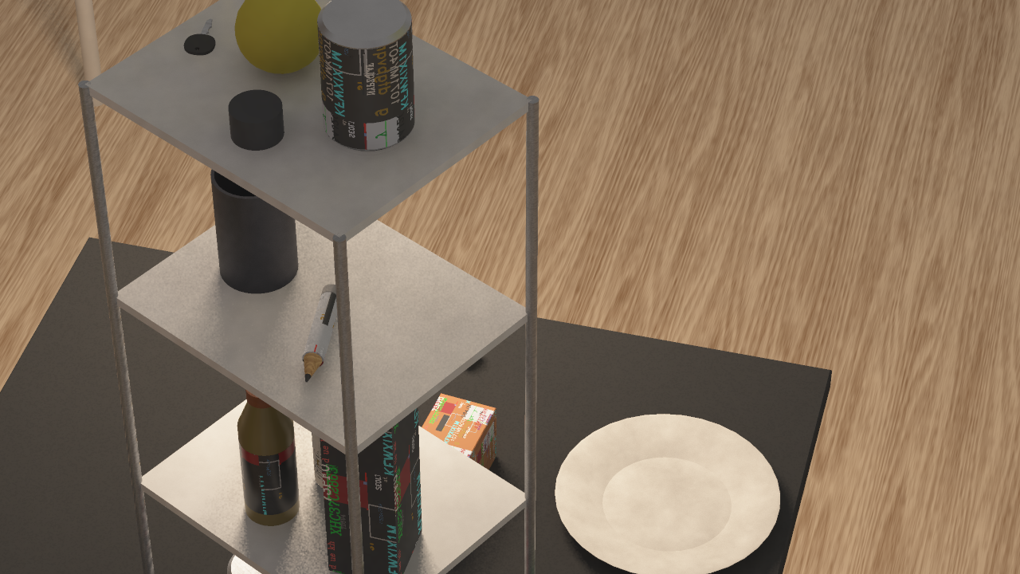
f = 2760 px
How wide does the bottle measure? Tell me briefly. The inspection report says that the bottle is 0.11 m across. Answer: The true width of the bottle is 0.11 m.
